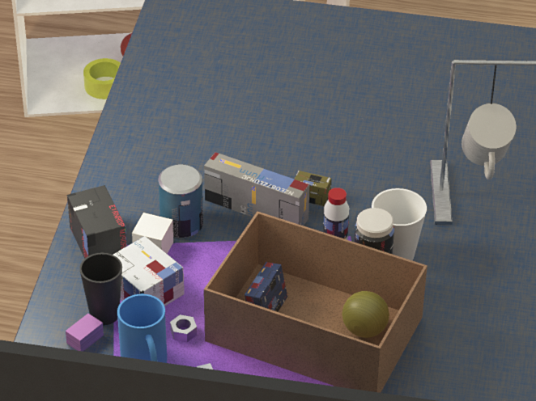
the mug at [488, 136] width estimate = 8 centimetres
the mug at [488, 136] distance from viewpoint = 307 centimetres
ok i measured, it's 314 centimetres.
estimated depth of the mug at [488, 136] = 314 centimetres
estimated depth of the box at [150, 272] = 306 centimetres
